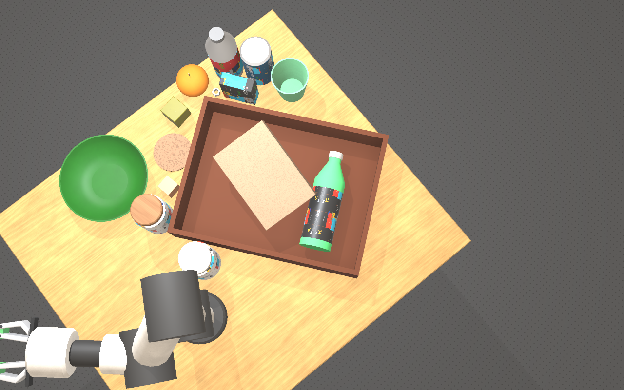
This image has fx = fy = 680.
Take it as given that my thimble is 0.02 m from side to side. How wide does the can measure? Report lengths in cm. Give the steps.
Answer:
Depth ~ 141.2 cm
Edge pixels: (243, 65), (272, 56)
Apparent size = sqrt((272 - 243)**2 + (65 - 56)**2) = 30 px
True size = depth * apparent size / focal length = 141.2 * 30 / 680 = 6.2 cm
